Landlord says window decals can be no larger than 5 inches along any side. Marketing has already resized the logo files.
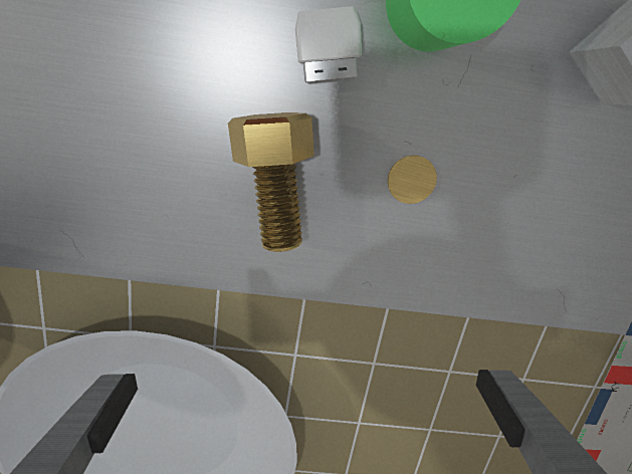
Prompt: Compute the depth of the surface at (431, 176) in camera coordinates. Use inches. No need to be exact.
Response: About 7 inches.

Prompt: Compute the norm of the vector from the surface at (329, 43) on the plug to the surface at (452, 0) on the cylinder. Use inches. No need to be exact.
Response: About 2 inches.

